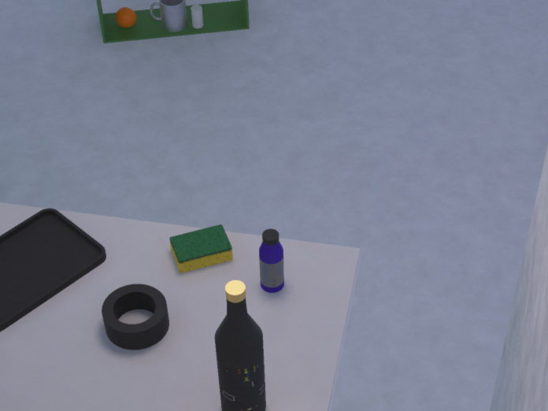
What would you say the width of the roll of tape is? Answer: 11 cm
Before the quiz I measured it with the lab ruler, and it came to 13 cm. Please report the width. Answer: 13 cm
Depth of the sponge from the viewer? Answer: 240 cm
